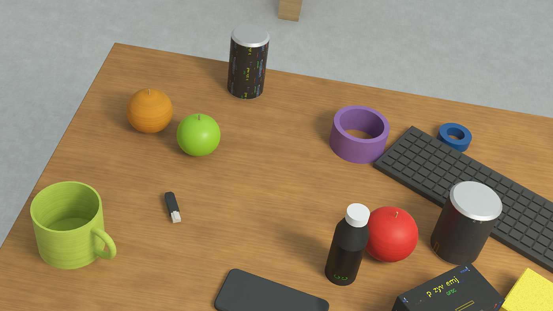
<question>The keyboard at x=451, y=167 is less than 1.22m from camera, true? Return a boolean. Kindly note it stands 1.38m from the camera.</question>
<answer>false</answer>
